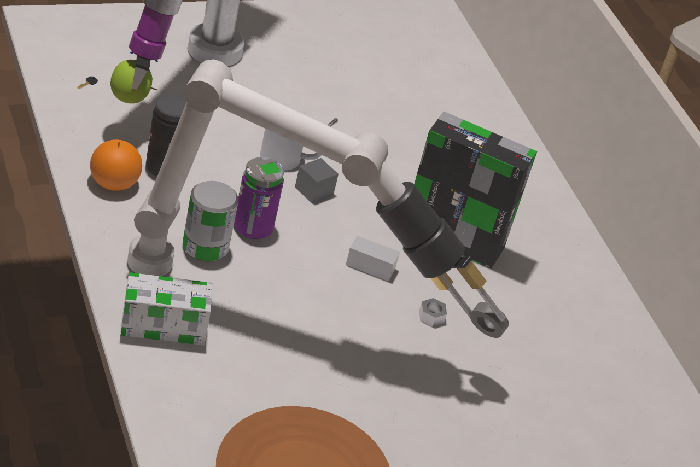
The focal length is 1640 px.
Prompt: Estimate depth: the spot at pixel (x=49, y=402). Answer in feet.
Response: approx. 10.7 ft

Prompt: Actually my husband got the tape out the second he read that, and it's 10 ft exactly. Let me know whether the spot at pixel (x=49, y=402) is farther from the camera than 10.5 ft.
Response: no

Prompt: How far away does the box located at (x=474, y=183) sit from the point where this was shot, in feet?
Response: approx. 8 ft

